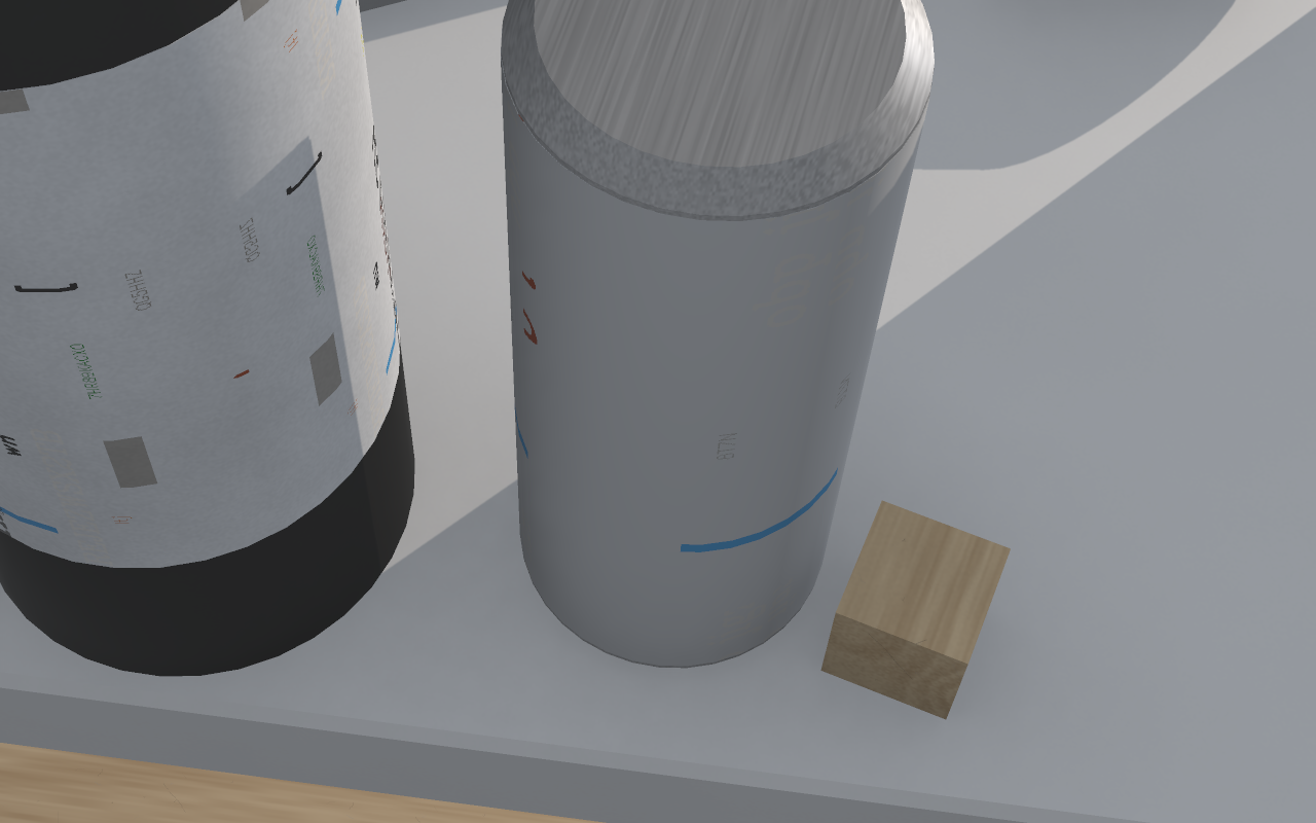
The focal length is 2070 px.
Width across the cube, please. I'd estimate 2.2cm.
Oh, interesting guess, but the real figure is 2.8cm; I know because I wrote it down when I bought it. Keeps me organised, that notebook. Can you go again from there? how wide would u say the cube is 2.8cm
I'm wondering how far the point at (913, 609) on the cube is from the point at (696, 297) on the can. 12.4cm
